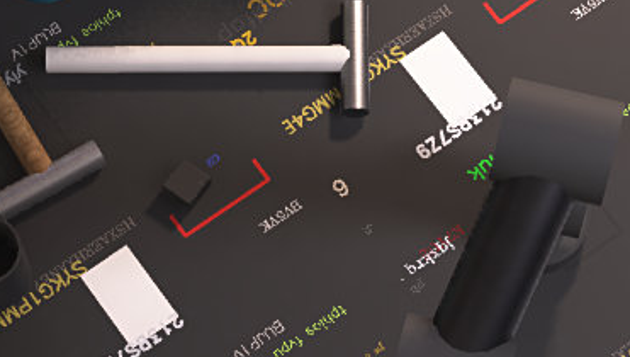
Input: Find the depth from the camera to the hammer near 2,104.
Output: Roughly 2.32 m.
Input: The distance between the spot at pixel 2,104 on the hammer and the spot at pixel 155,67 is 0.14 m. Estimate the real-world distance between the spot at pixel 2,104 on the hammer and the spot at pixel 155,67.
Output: 0.14 m.
